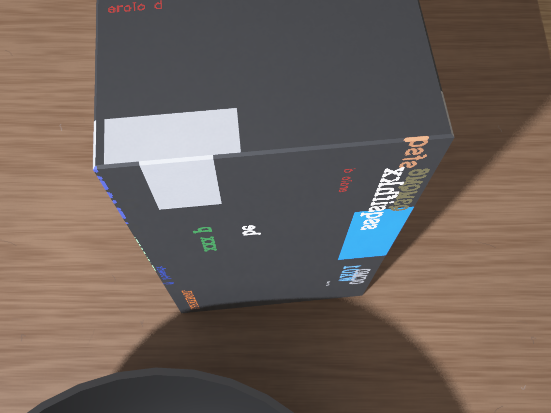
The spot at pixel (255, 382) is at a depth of 288 mm.
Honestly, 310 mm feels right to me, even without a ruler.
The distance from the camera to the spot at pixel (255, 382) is 288 mm.
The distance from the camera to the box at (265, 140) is 152 mm.
